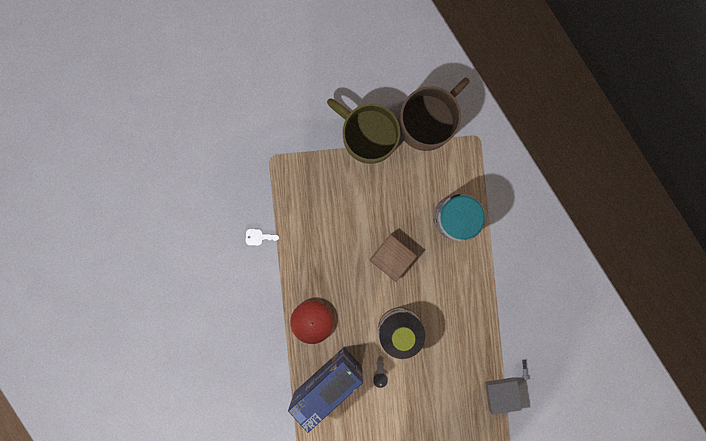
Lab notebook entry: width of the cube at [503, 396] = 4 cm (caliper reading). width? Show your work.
Real span ≈ 4.0 cm, as given
No estimate is needed, so the answer is 4.0 cm.
